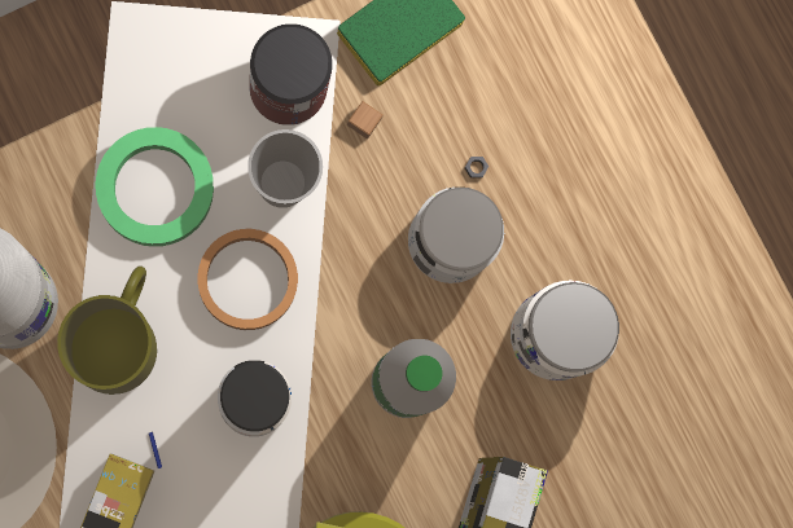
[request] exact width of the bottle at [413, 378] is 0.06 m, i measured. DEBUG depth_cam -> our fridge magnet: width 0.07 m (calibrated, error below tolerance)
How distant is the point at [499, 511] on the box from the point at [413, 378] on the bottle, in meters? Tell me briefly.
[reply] Straight line: 0.11 m.
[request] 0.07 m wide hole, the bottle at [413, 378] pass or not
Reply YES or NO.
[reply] YES
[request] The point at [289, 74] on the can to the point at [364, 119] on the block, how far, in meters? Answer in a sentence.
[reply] It comes to 0.09 m.
